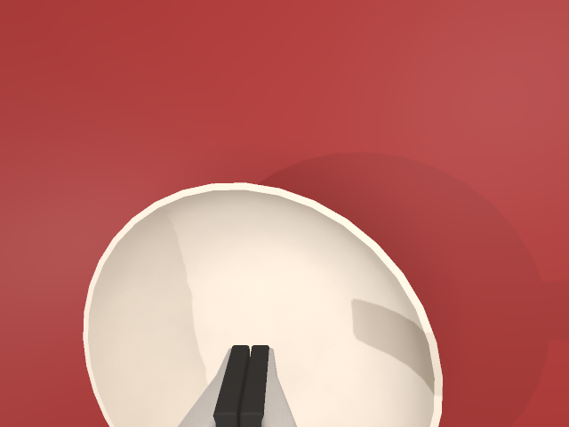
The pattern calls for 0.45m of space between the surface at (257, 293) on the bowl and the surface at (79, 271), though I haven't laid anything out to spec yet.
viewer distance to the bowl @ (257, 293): 0.19m
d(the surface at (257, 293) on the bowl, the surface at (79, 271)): 0.13m
